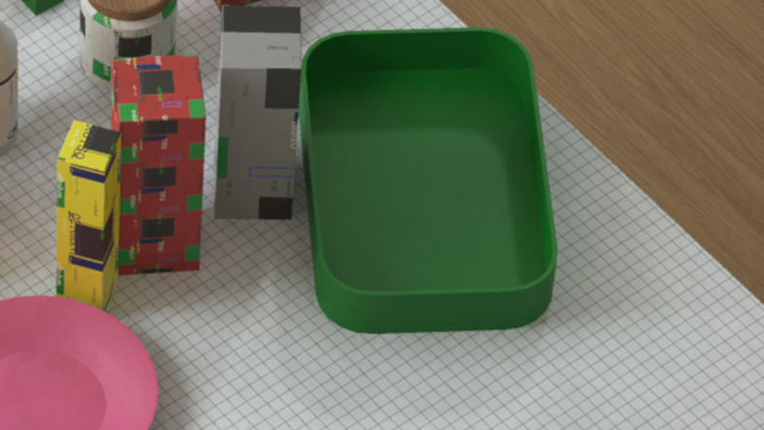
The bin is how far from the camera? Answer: approx. 4.4 meters
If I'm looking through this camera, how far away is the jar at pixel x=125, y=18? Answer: approx. 4.38 meters
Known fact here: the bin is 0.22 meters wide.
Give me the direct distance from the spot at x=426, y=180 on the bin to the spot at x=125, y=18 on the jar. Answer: approx. 0.3 meters
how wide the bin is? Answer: 0.22 meters
